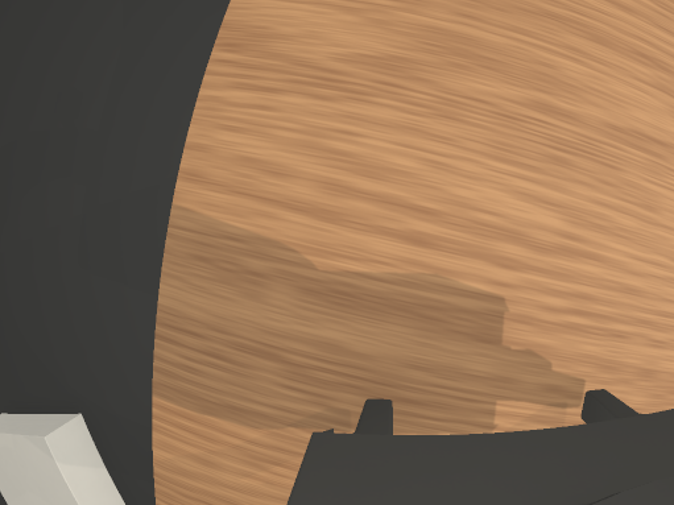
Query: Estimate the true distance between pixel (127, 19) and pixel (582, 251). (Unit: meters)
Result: 1.53
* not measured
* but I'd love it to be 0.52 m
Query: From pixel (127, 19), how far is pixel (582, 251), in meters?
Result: 1.53
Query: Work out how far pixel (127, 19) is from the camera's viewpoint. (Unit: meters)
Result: 1.106
